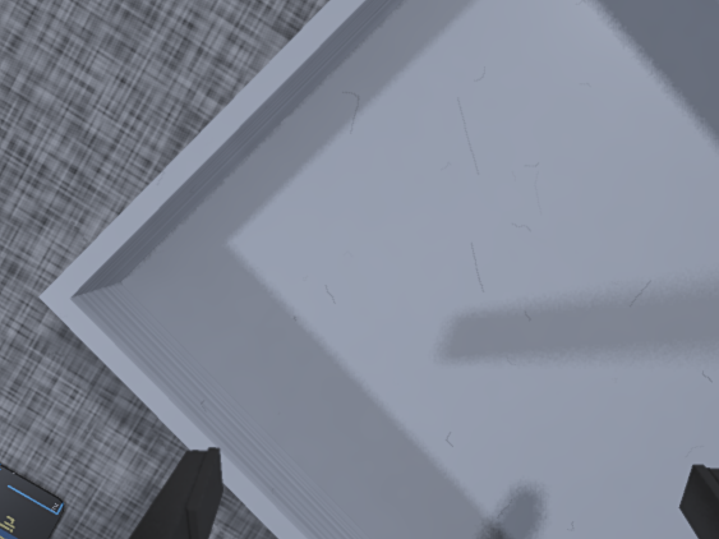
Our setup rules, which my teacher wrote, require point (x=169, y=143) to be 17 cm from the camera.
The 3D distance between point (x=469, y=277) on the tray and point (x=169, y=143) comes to 9 cm.
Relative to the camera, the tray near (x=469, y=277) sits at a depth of 16 cm.
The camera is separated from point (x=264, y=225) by 16 cm.
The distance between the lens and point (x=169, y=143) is 16 cm.
